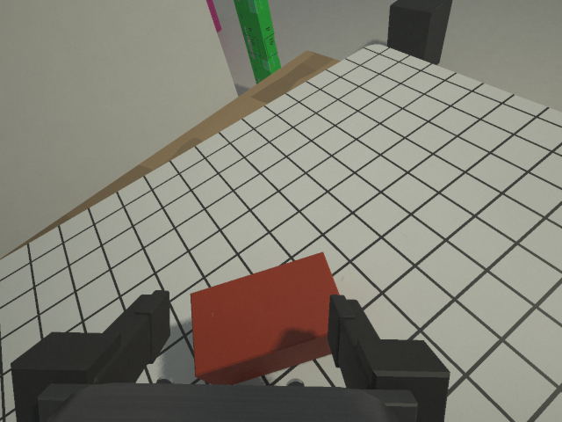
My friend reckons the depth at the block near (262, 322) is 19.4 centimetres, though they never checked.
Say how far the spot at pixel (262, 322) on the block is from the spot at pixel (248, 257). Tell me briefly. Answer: About 8.3 centimetres.
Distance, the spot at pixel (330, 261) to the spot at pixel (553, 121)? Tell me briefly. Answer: Close to 23.6 centimetres.
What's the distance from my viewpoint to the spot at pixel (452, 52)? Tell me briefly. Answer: 175.7 centimetres, roughly.
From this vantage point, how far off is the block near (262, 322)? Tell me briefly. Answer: Roughly 17.7 centimetres from the viewpoint.
